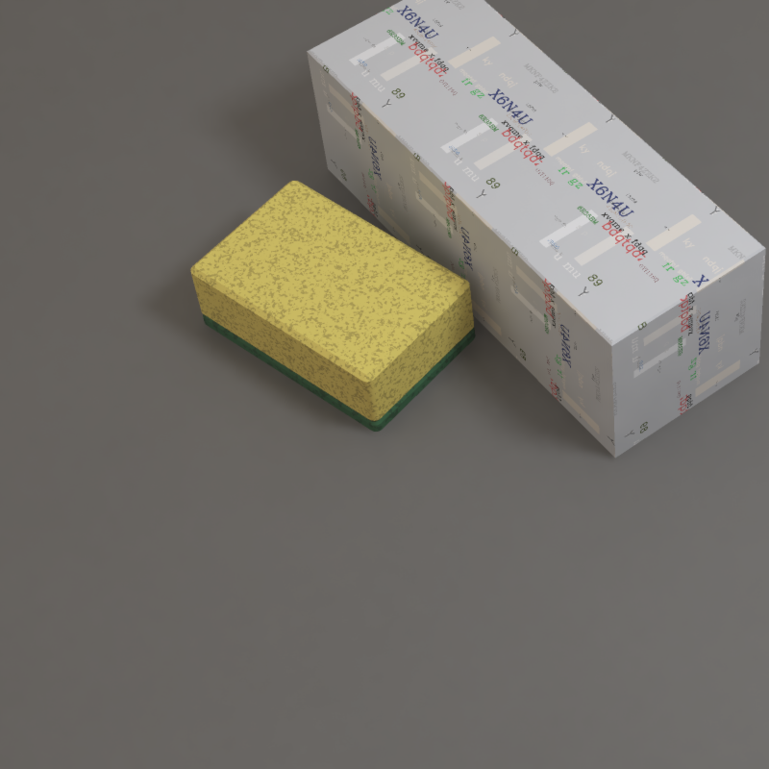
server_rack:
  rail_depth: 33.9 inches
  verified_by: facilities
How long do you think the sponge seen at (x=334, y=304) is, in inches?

approximately 3.9 inches

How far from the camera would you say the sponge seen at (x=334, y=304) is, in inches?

approximately 32.5 inches

